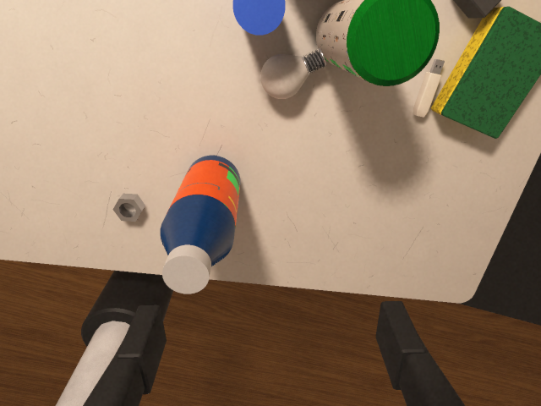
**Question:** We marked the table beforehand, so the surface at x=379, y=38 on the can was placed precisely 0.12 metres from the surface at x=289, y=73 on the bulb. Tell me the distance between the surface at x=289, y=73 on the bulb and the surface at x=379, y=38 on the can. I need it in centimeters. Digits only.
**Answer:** 12

